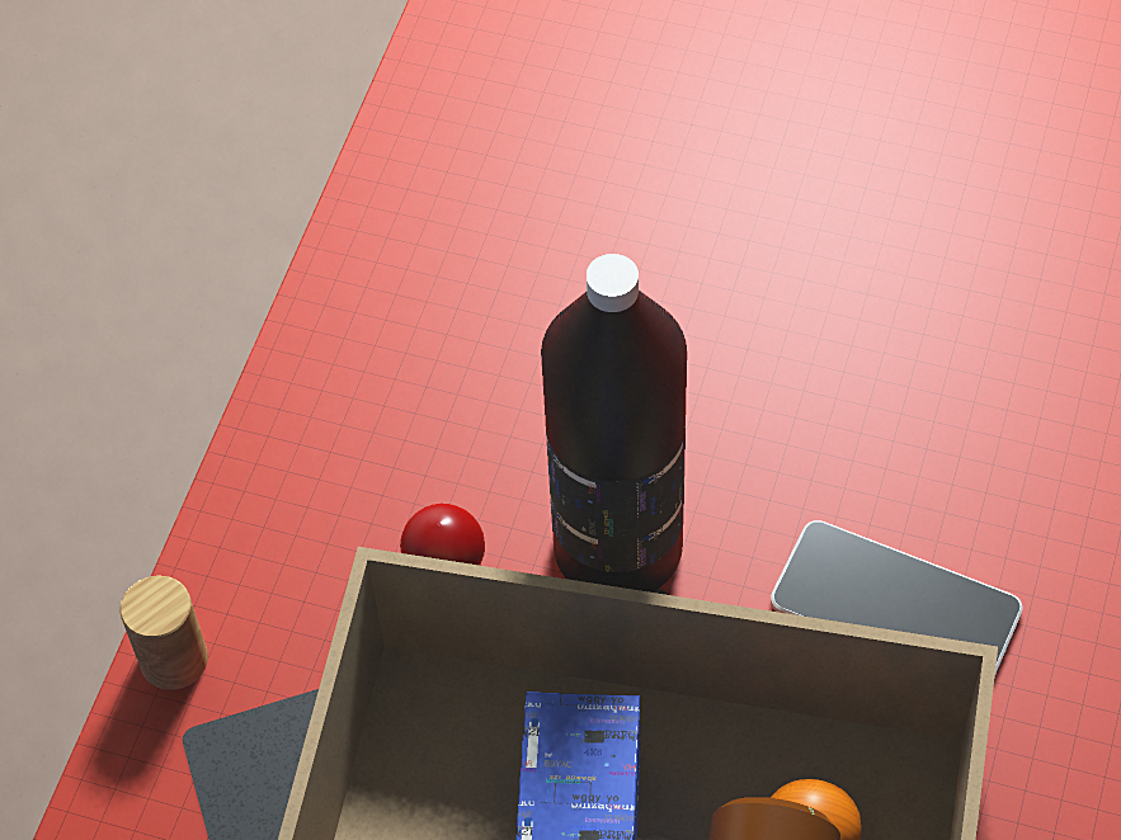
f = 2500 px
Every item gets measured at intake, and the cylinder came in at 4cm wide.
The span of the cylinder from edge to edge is 4cm.
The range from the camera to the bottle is 136cm.
